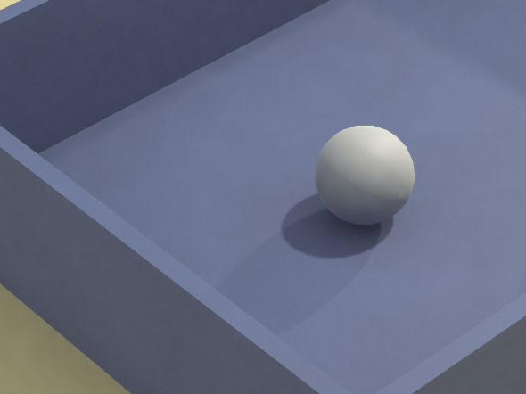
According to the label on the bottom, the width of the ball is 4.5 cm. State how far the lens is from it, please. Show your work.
Actual size ≈ 4.5 cm (given)
Edges: (315, 175), (414, 175)
Size in pixels = 414 - 315 = 99 px
Focal length ≈ 1940 px
Distance from the camera = focal length × actual size / size in pixels = 1940 × 4.5 / 99 = 88.2 cm
